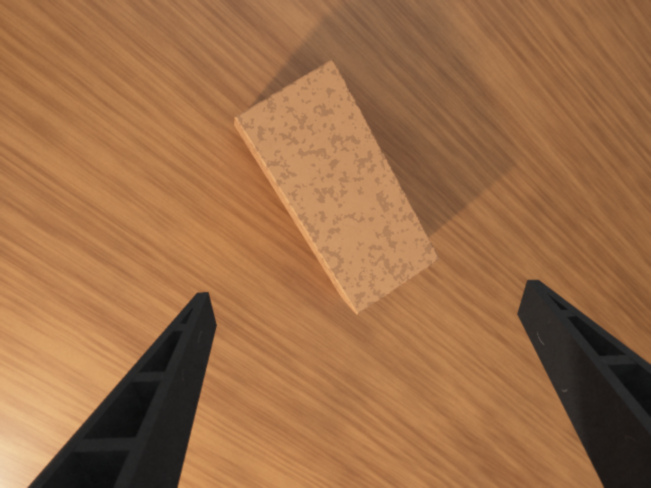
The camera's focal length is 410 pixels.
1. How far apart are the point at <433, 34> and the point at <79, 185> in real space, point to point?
Looks like 216 mm.
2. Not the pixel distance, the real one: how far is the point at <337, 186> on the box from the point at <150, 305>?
About 125 mm.
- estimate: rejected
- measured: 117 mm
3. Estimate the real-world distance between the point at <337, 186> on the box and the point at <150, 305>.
I get 117 mm.
